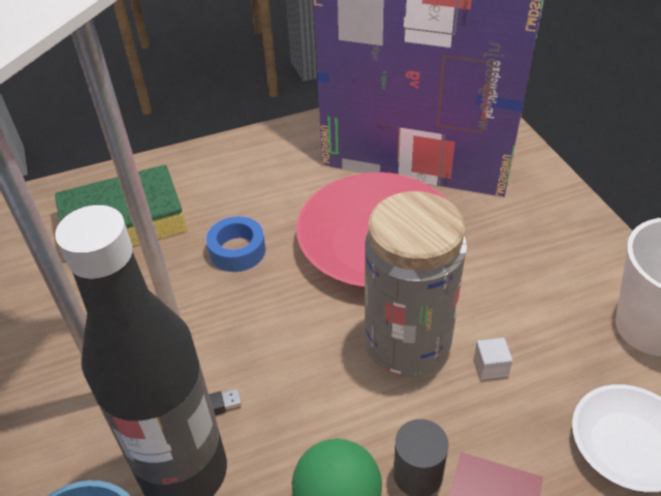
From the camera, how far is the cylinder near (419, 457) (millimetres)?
about 440 mm
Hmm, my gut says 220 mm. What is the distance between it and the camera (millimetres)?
about 440 mm
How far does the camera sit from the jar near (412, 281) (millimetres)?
about 448 mm
